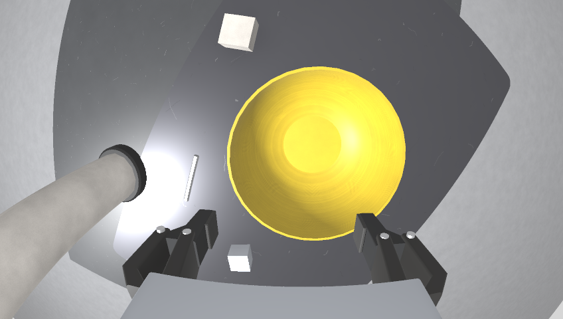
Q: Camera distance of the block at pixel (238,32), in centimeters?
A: About 25.6 centimetres.
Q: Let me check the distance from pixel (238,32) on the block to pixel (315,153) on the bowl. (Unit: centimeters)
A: Close to 17.8 centimetres.
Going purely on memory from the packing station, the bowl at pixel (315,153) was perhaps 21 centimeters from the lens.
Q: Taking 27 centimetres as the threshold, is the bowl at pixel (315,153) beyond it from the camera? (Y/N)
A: Y.
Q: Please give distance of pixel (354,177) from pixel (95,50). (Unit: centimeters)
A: Roughly 43.2 centimetres.
